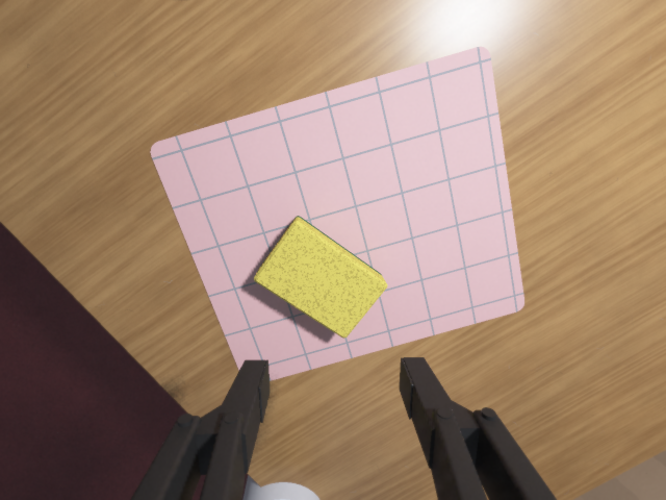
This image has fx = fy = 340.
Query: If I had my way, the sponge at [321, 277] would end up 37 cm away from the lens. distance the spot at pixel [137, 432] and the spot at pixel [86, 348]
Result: Approx. 40.3 cm.
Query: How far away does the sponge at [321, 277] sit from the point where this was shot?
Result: Approx. 26.7 cm.
